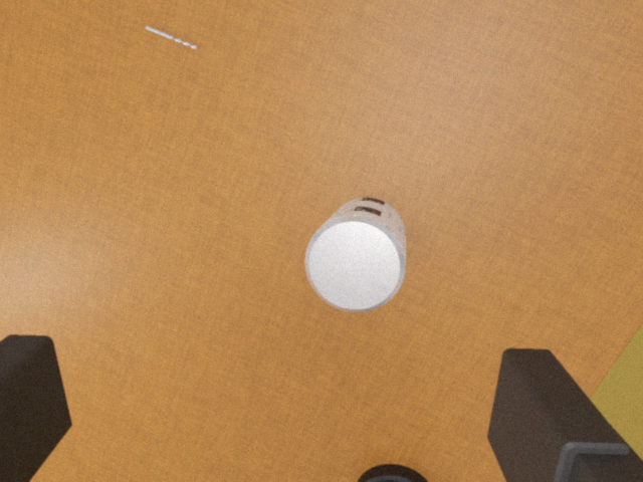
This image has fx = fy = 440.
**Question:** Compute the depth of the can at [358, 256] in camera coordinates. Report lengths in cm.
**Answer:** 31.3cm

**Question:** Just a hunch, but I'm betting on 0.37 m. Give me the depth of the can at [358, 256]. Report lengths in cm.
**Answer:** 31.3cm

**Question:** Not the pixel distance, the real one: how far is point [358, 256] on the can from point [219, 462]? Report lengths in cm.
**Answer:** 35.3cm

